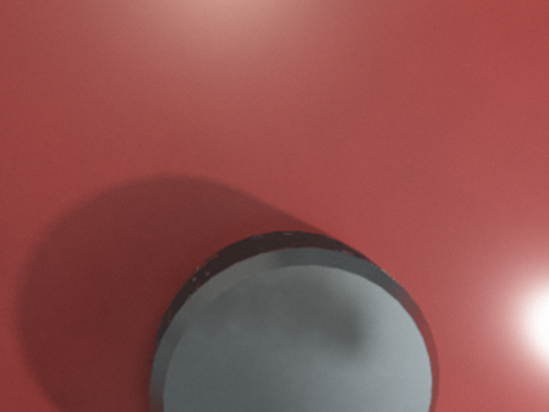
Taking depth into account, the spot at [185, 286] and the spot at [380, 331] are 2 inches apart.
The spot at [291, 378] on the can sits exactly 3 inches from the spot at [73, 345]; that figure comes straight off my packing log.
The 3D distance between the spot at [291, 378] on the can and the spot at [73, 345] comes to 3 inches.
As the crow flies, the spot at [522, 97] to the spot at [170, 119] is 5 inches.
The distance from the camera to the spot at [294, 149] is 9 inches.
